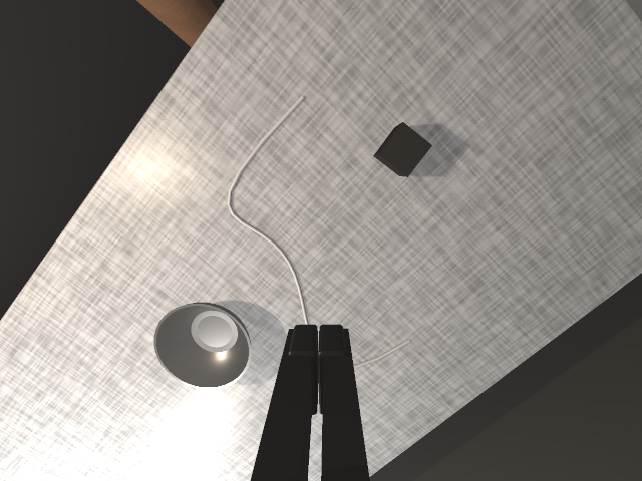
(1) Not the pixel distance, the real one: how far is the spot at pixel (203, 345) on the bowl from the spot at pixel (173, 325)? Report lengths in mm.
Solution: 51 mm.
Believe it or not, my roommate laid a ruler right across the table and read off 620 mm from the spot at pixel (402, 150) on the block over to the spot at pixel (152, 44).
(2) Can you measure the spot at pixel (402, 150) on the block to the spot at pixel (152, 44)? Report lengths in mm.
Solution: 620 mm.
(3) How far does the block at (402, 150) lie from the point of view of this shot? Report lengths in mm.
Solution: 283 mm.
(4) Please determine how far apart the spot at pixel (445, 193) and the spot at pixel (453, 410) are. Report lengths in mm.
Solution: 307 mm.
